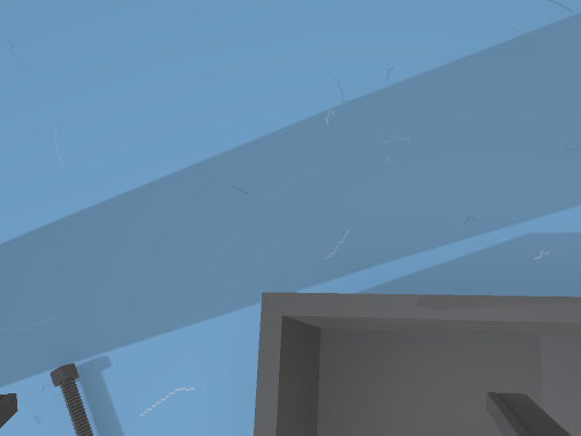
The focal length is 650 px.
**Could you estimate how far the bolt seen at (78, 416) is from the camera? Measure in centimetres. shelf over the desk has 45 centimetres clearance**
around 24 centimetres

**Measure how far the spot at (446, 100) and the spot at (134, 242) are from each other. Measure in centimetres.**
around 13 centimetres

